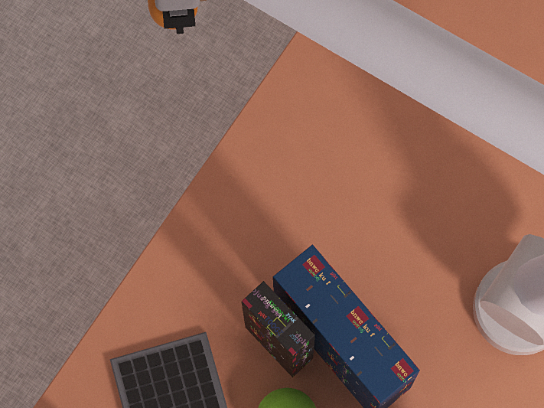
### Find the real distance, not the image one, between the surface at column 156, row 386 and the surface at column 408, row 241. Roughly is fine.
I get 0.4 m.

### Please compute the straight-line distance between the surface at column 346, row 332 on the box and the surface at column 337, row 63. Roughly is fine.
It's about 0.4 m.

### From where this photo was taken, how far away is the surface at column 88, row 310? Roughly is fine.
I'd say 2.8 m.

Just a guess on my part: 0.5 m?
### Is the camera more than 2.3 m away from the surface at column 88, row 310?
Yes

